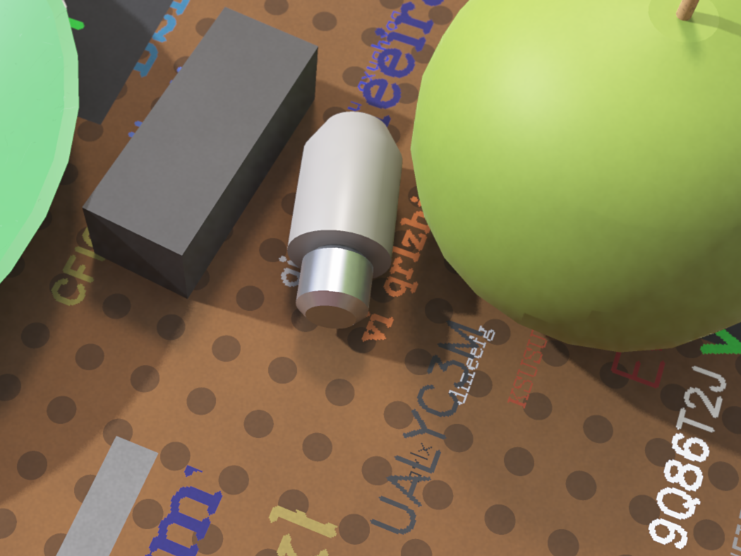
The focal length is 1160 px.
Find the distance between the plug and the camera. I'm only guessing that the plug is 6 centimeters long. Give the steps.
True size: about 4.7 cm
Edges: (329, 328), (359, 112)
Size in pixels = sqrt((359 - 329)^2 + (328 - 112)^2) = 218 px
Distance from the camera = focal length * true size / size in pixels = 1160 * 4.7 / 218 = 25.0 cm
